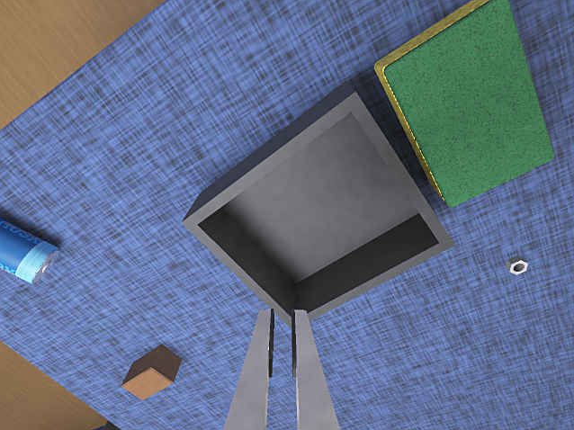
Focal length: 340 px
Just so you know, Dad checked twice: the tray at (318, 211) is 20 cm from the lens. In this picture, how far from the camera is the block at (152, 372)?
Approx. 24.5 cm.
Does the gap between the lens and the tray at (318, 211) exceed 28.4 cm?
No.
